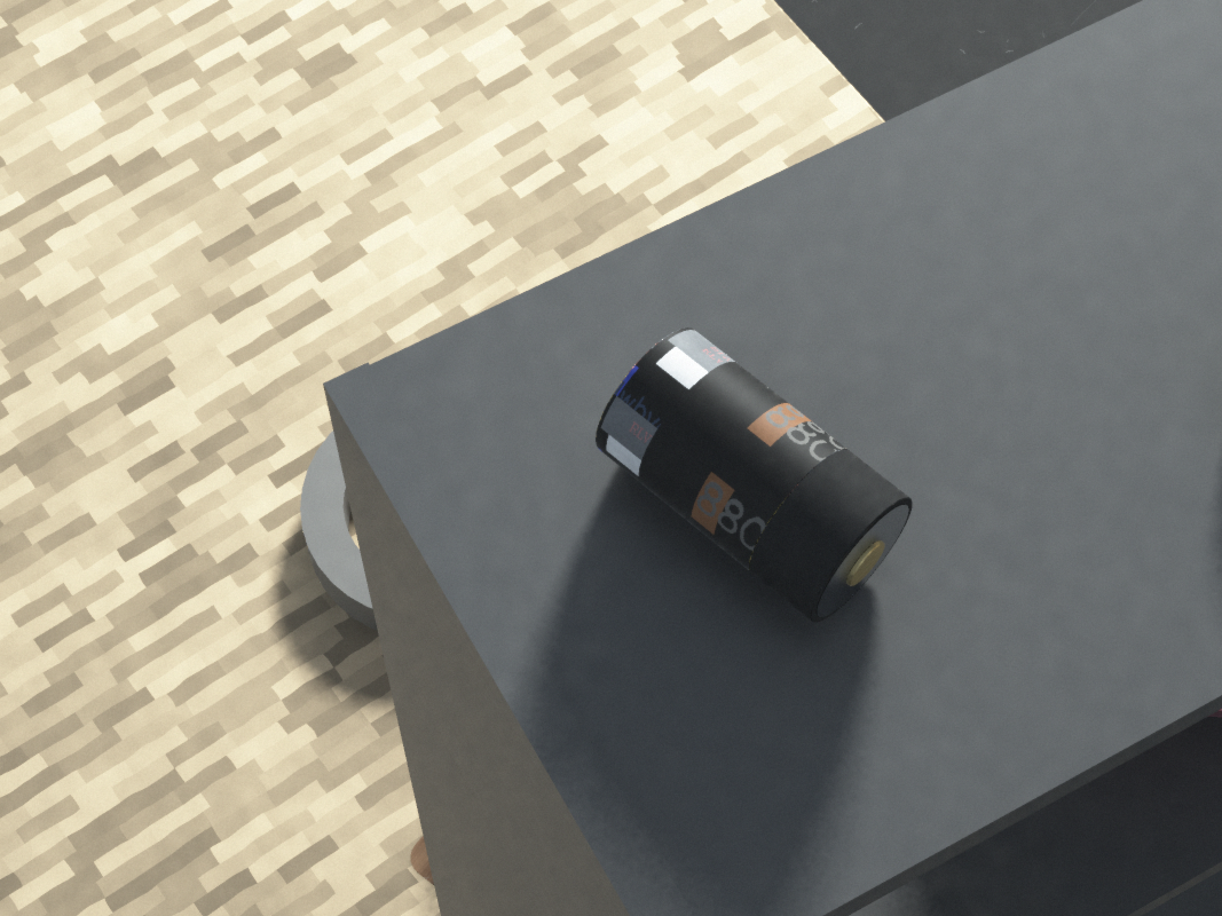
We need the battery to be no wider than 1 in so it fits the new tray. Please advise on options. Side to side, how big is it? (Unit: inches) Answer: 1.3 in
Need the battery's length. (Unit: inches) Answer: 2.6 in
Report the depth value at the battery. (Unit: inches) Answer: 20.7 in
